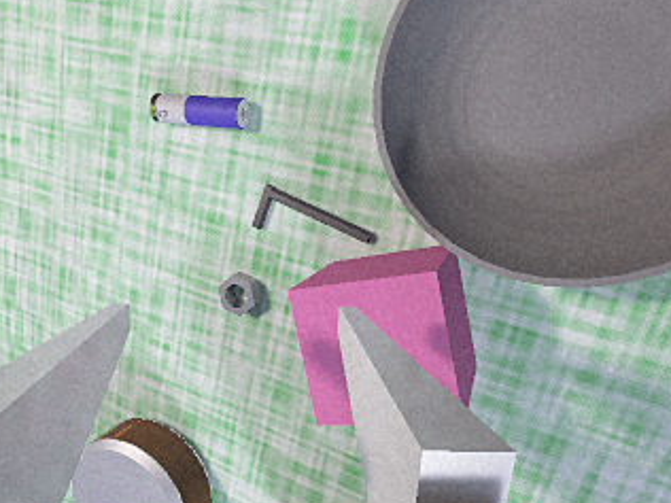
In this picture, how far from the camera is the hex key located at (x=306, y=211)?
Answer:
Approximately 24.9 centimeters
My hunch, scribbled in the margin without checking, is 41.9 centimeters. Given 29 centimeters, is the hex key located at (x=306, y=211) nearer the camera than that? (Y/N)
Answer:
Y
